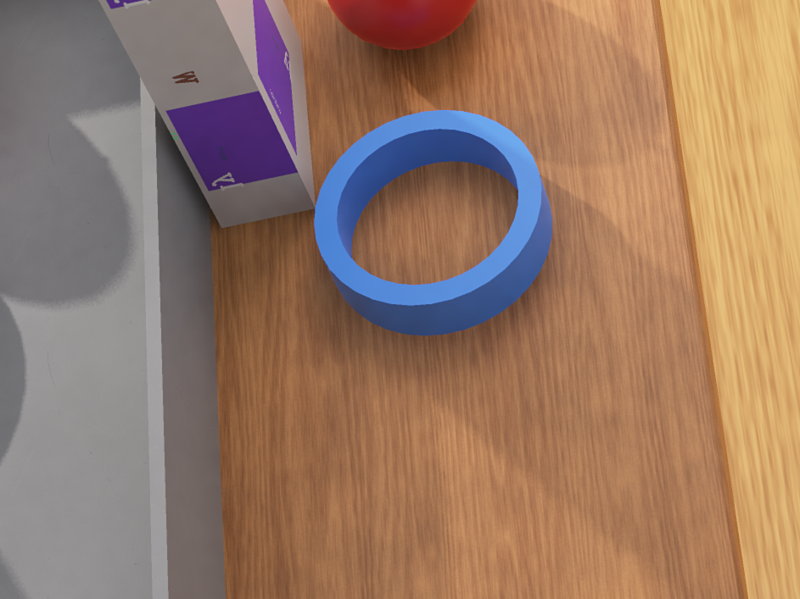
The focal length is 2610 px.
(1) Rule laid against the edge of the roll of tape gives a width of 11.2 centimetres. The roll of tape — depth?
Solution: around 130.5 centimetres
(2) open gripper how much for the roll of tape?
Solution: 11.2 centimetres
